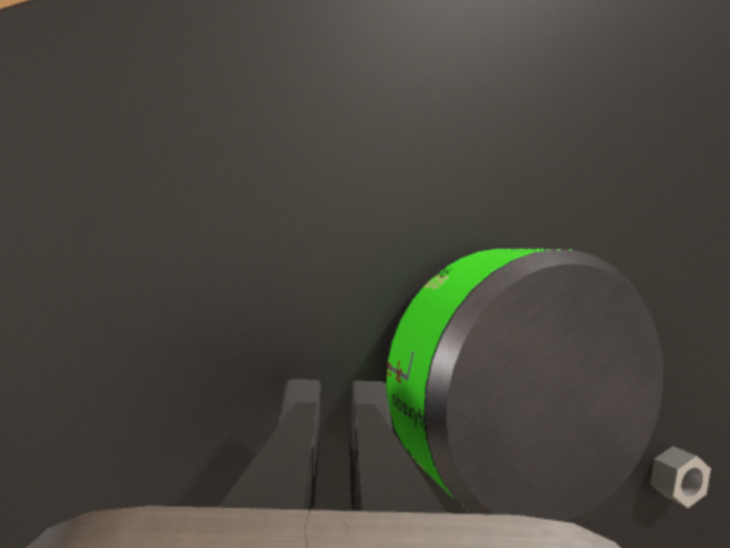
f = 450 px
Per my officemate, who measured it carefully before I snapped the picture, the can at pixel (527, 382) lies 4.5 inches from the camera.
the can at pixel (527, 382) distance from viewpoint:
4.5 inches.
